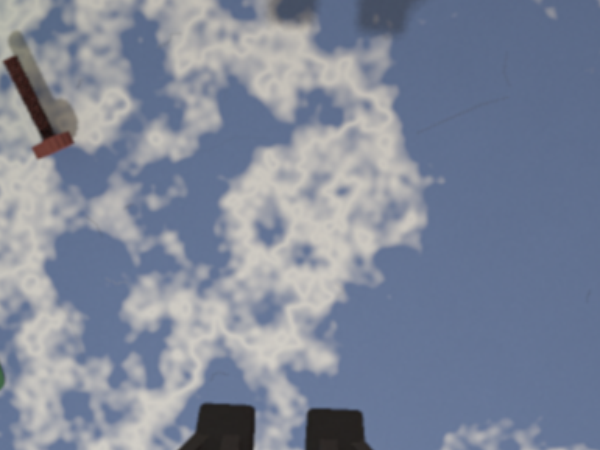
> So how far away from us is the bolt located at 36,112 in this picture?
Approximately 8.5 inches
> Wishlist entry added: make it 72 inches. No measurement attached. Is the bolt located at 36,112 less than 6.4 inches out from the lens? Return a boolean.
False
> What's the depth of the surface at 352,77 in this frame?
Approximately 8.5 inches
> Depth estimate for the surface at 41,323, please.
Approximately 9.1 inches
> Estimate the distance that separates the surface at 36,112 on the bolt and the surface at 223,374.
Approximately 3 inches
